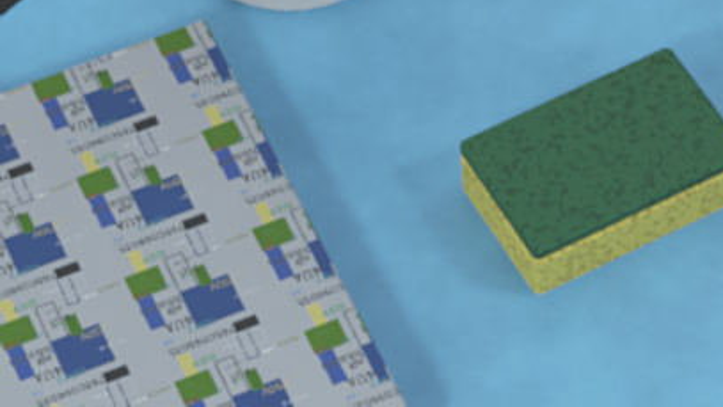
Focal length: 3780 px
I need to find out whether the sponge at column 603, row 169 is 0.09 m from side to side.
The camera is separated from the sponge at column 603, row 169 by 1.43 m.
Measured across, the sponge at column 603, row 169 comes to 0.07 m.
